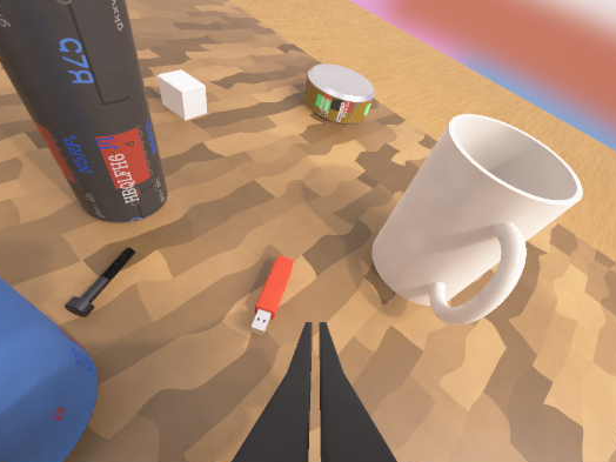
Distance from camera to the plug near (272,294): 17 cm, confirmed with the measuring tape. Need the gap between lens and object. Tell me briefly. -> 17 cm from the camera.
